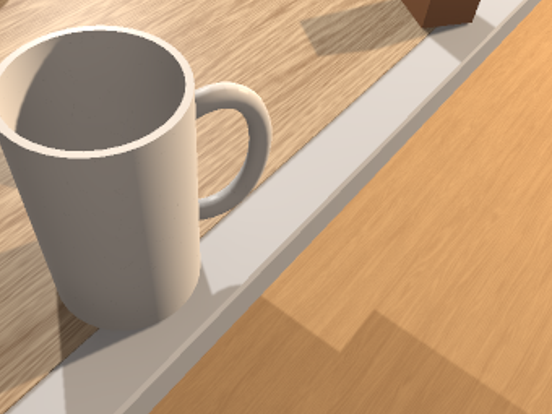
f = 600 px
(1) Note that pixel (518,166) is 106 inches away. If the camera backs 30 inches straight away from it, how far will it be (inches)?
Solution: Going by the figure you gave, it's 136 inches.
